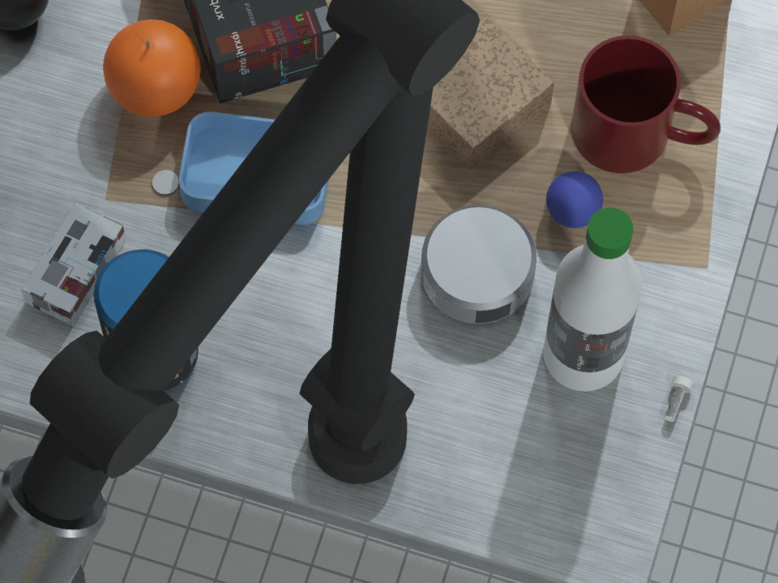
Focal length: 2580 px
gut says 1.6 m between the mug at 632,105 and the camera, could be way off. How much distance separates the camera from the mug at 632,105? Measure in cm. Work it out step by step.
Physical size ≈ 9.2 cm
Edge pixels: (571, 125), (680, 82)
Size in pixels = √((680 - 571)² + (125 - 82)²) = 117 px
Distance from the camera = focal length · physical size / size in pixels = 2580 · 9.2 / 117 = 202.9 cm
